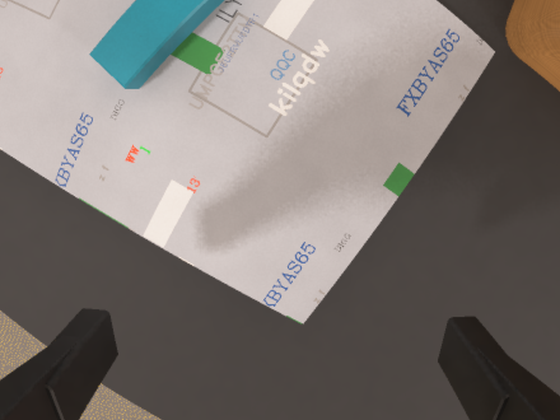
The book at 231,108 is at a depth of 126 mm.
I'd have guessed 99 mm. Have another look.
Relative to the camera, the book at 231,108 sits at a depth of 126 mm.
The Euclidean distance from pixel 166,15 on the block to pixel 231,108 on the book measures 38 mm.
